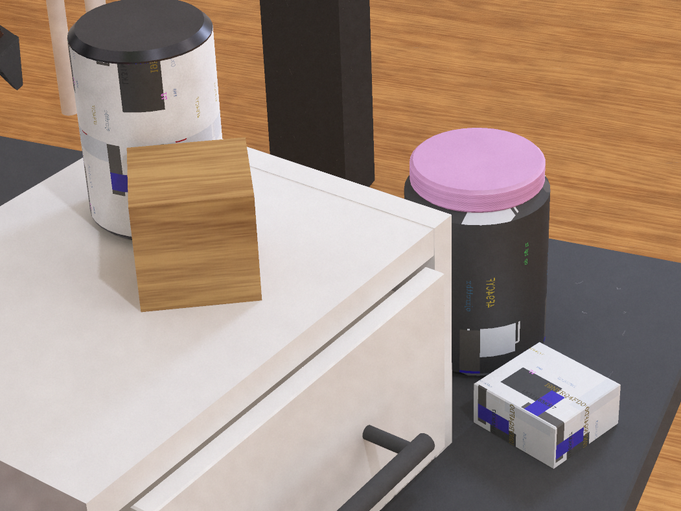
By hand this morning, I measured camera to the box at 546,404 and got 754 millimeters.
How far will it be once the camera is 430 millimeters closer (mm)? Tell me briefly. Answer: Going by the figure you gave, it's 324 millimeters.
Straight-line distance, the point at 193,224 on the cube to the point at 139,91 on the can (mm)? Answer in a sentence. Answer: The distance from the point at 193,224 on the cube to the point at 139,91 on the can is 61 millimeters.
